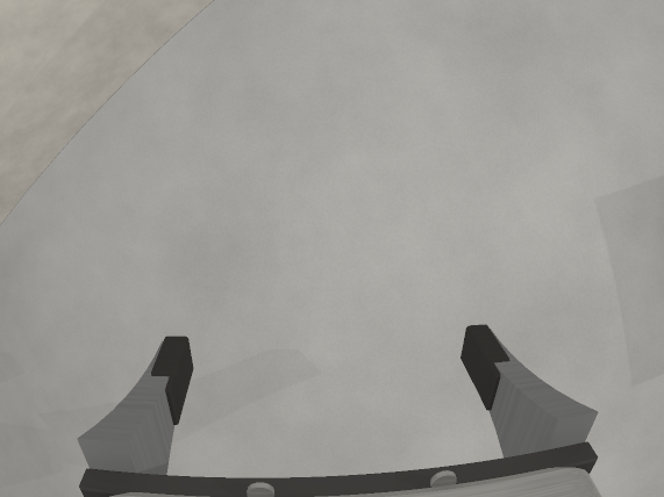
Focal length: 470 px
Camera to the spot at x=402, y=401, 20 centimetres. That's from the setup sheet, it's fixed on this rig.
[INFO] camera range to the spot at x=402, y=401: 20 centimetres
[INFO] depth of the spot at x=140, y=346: 22 centimetres
